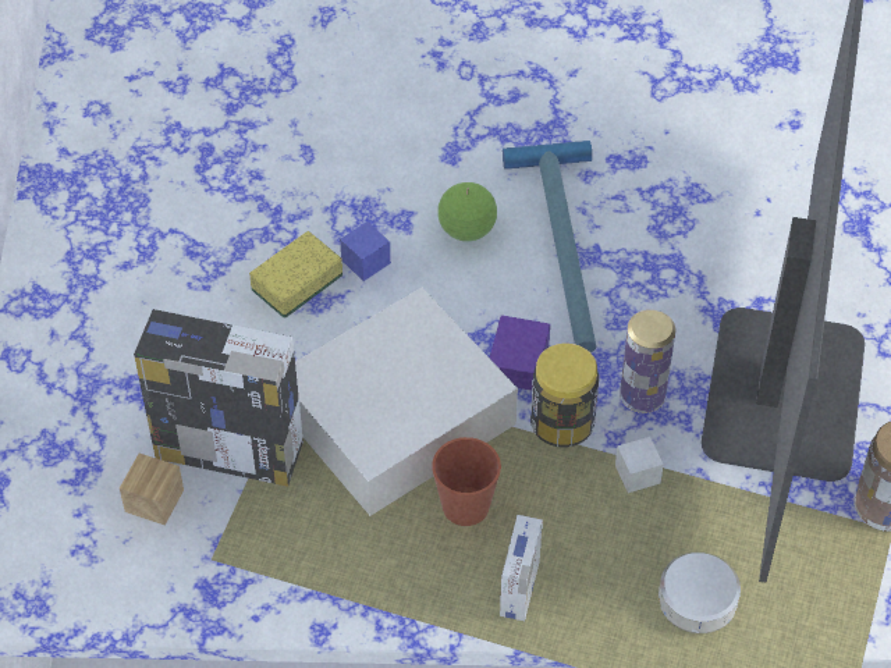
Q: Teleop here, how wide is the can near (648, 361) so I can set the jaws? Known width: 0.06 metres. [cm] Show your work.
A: Physical span = 6.0 cm (as stated)
So the width is 6.0 cm.
